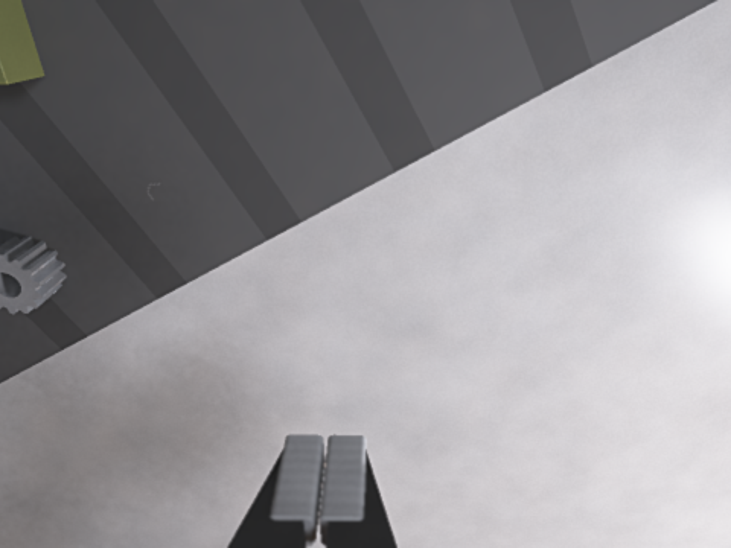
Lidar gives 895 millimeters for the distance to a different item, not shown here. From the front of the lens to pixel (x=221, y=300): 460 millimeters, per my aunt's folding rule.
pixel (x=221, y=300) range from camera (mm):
460
